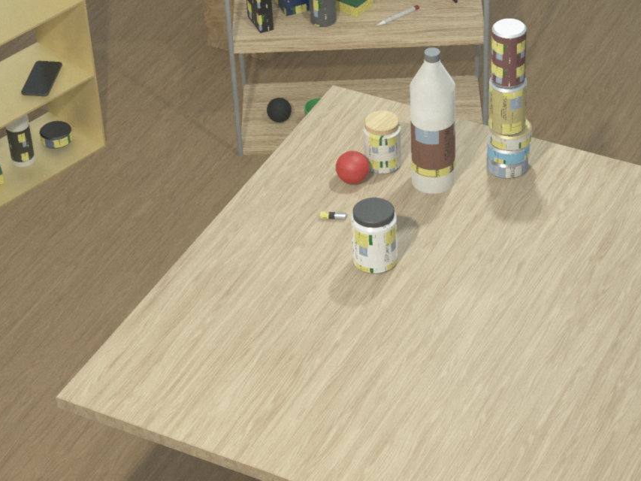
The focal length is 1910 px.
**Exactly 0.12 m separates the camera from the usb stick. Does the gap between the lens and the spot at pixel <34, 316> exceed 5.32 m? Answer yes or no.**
no

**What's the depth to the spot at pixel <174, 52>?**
5.4 m

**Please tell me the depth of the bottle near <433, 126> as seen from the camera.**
3.74 m

